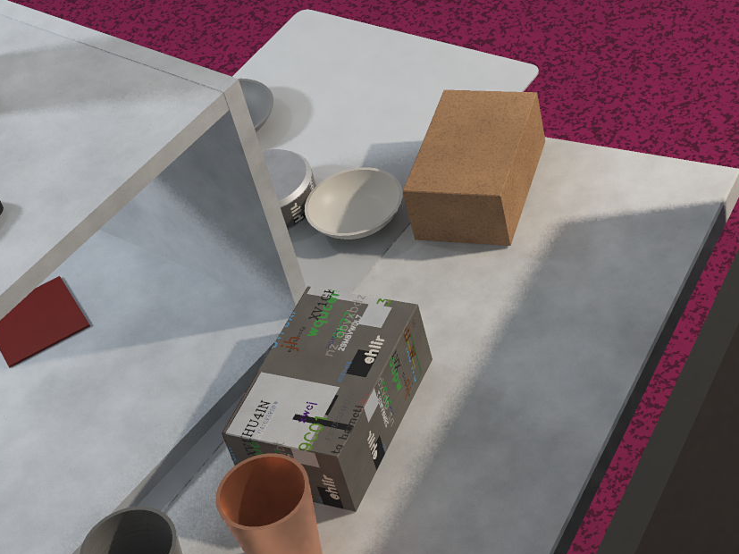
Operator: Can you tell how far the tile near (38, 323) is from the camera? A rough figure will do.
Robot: 145cm.
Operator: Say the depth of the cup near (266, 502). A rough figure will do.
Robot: 121cm.
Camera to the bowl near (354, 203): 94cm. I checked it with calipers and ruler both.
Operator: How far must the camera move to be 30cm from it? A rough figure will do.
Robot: 64cm.
